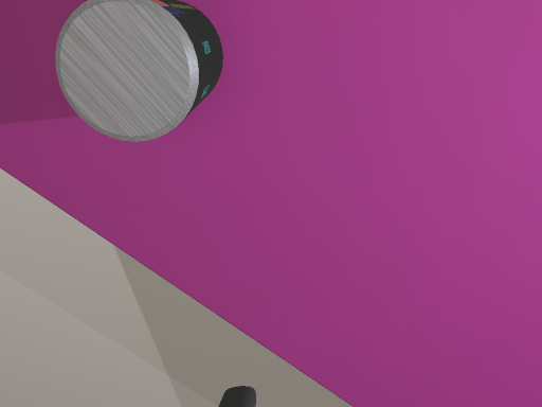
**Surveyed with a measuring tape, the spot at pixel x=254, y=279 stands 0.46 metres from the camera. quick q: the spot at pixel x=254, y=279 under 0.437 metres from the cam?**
No

